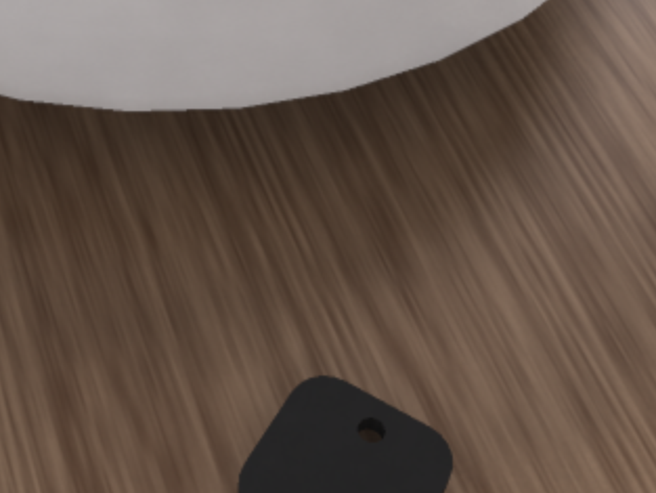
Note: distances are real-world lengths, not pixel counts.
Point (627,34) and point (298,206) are 73 millimeters apart.
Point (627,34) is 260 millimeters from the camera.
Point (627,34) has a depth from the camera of 260 millimeters.
